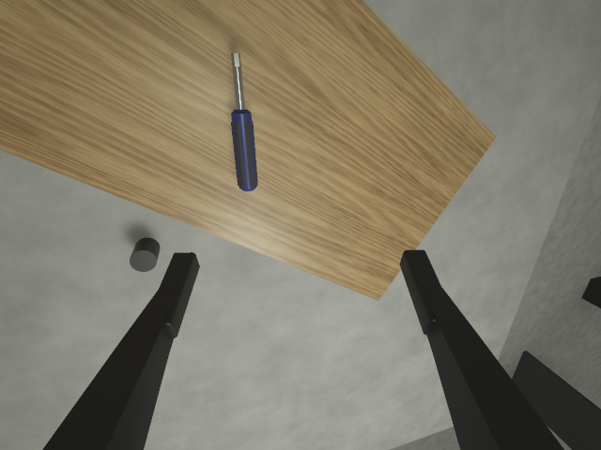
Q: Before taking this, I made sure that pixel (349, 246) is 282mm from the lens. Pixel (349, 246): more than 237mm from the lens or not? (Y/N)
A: Y
